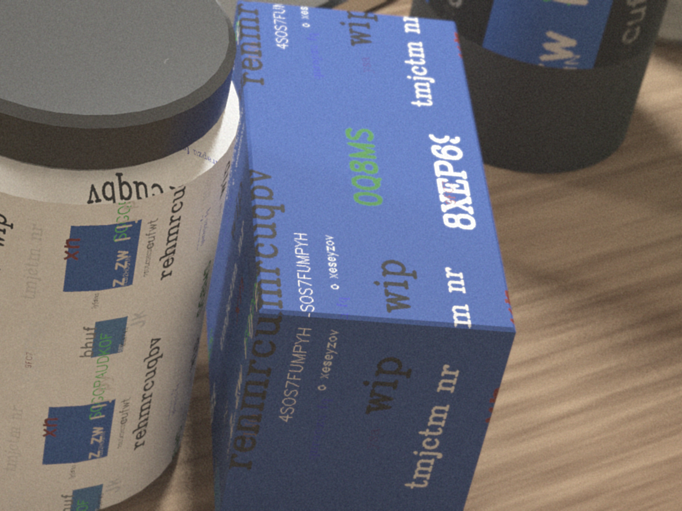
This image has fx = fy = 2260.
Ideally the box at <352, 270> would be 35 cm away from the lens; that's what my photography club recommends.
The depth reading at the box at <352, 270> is 52 cm.
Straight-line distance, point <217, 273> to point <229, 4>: 14 cm.
